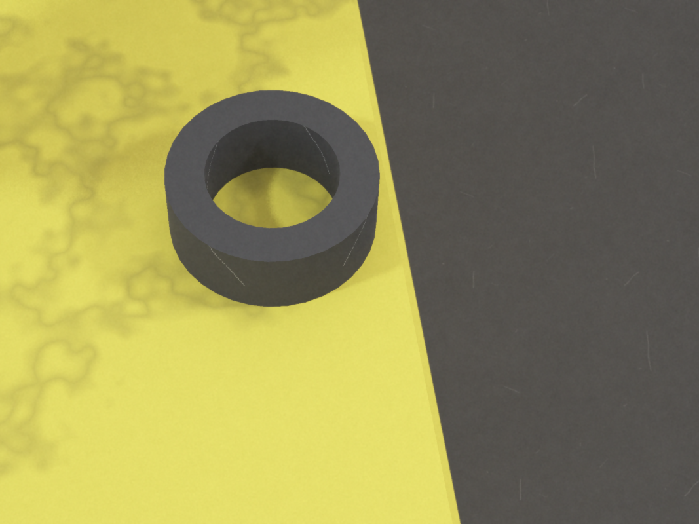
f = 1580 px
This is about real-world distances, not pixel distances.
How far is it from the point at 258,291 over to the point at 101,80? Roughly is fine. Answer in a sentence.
A string stretched from the point at 258,291 to the point at 101,80 would measure 8 centimeters.
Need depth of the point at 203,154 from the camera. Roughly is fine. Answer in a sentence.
Relative to the camera, the point at 203,154 sits at a depth of 37 centimeters.
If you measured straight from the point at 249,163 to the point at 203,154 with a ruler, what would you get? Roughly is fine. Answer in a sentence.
As the crow flies, the point at 249,163 to the point at 203,154 is 2 centimeters.
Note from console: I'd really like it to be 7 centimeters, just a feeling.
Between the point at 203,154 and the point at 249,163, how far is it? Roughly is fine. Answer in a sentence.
A straight line from the point at 249,163 to the point at 203,154 would be 2 centimeters long.
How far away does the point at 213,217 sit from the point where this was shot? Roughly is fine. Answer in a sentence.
Relative to the camera, the point at 213,217 sits at a depth of 36 centimeters.
